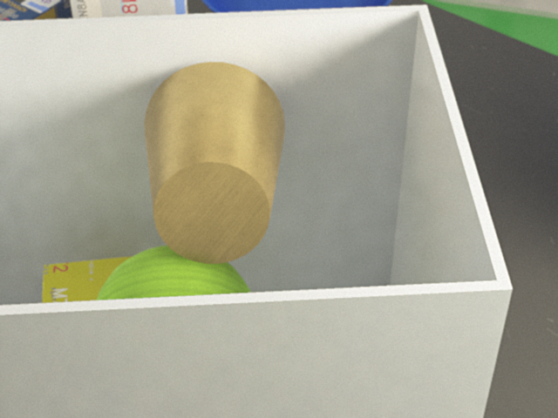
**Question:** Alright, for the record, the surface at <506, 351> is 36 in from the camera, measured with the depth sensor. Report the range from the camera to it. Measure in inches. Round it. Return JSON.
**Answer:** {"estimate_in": 36}

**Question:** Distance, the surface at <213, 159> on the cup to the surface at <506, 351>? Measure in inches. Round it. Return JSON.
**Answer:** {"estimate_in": 15}

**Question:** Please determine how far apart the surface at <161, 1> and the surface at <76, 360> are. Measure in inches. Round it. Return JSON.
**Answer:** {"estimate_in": 15}

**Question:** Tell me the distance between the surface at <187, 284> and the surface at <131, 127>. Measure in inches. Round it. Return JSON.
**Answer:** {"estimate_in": 7}

